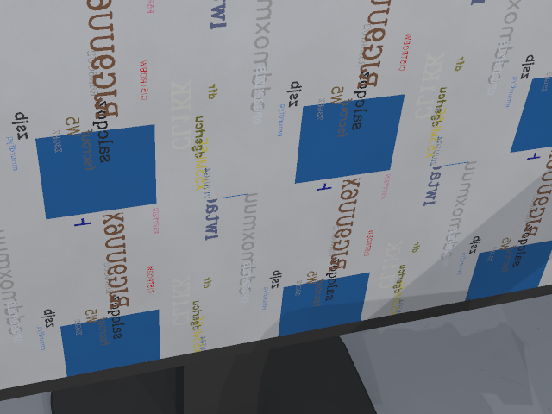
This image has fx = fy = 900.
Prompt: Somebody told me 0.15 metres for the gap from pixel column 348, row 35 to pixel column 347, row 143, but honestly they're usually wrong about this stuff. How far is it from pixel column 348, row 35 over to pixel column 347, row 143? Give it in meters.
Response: 0.06 metres or so.

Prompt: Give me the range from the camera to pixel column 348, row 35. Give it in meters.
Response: 0.42 metres.

